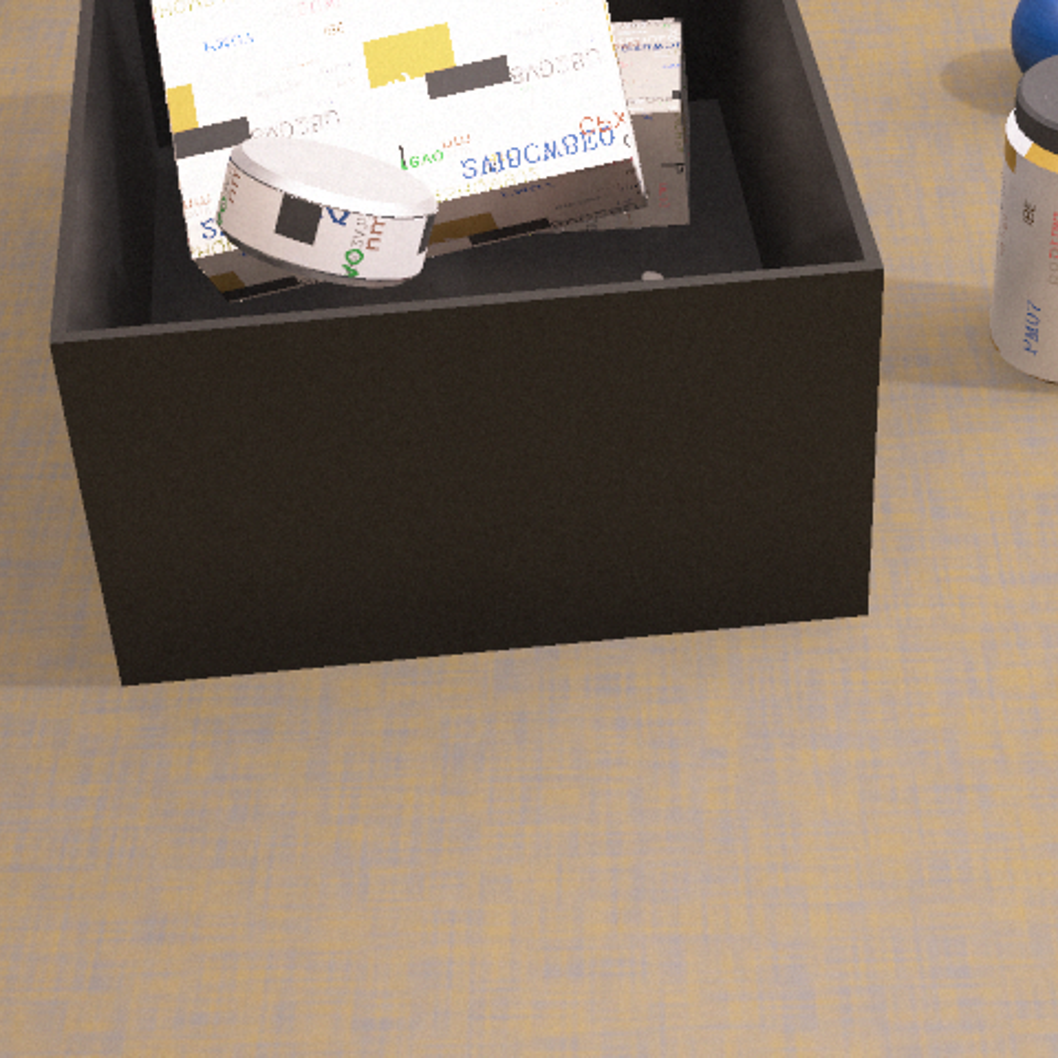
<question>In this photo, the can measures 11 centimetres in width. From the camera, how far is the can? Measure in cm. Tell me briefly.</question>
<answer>133.6 centimetres from the camera.</answer>
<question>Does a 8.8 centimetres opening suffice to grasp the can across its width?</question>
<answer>no</answer>
